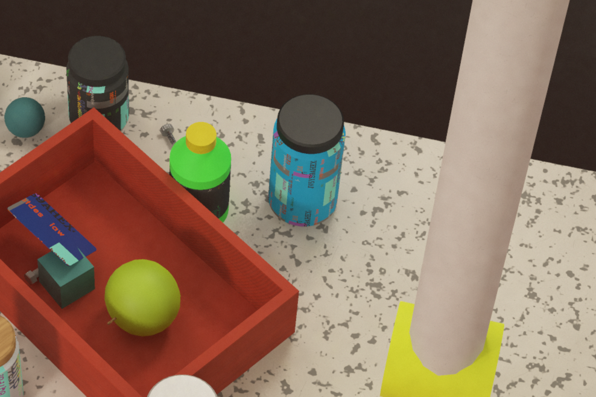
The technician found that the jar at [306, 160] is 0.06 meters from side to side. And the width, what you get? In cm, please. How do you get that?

Physical size = 6.0 cm (as stated)
So the width is 6.0 cm.
